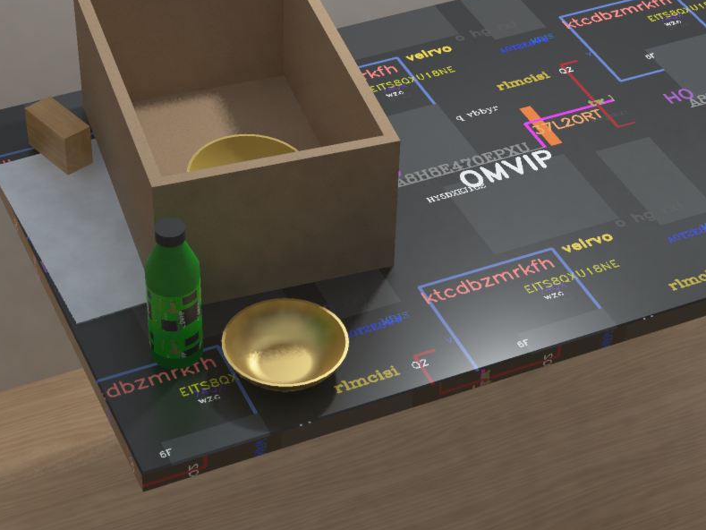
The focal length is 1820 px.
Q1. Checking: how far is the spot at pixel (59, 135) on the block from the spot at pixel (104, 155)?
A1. About 0.06 m, straight-line.

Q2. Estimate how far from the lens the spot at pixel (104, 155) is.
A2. It's 2.08 m away.

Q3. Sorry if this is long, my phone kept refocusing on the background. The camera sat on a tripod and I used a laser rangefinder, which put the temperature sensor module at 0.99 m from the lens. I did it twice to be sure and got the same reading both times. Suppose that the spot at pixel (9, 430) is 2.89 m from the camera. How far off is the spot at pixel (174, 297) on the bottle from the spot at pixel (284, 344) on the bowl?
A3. I get 0.16 m.

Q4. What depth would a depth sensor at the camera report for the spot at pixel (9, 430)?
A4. The depth is 2.89 m.

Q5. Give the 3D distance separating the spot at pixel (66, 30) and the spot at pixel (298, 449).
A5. It comes to 0.76 m.

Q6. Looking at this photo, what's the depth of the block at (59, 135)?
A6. The depth is 2.21 m.

